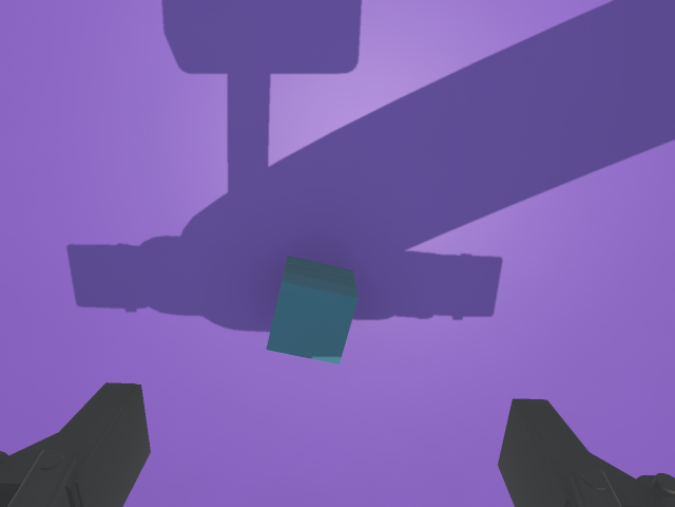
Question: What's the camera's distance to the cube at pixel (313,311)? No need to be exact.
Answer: 17 centimeters

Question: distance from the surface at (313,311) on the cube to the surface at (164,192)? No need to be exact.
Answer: 8 centimeters

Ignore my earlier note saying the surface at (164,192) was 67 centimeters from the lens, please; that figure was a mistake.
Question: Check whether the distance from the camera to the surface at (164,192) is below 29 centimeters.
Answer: yes

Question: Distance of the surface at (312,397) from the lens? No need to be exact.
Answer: 22 centimeters

